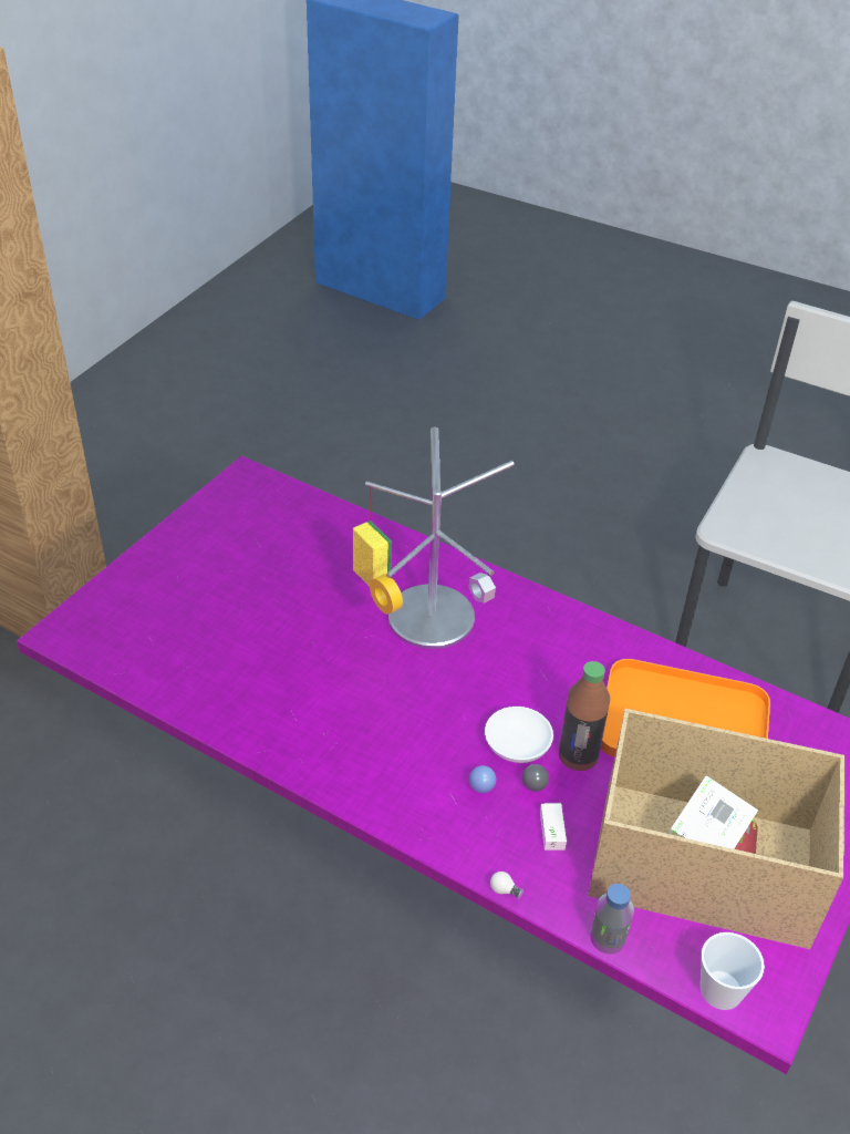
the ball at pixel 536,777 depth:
1.8m
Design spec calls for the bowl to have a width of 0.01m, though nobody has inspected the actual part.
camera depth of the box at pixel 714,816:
1.67m
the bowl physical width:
0.1m
